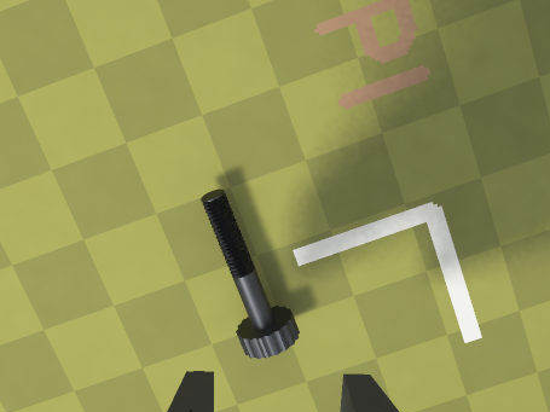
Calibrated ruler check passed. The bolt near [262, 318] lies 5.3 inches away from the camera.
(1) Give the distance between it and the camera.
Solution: 5.3 inches
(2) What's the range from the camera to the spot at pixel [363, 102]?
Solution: 5.2 inches
